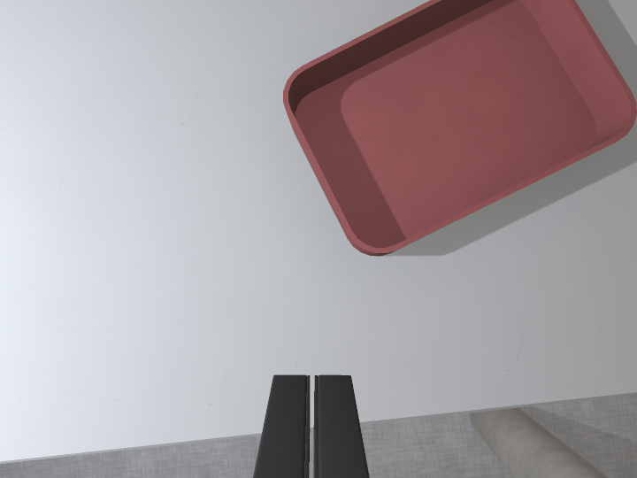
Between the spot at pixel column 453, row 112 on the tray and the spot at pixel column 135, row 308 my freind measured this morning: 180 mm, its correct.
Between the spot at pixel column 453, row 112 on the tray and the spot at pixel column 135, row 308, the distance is 180 mm.
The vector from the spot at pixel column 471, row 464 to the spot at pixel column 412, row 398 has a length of 598 mm.
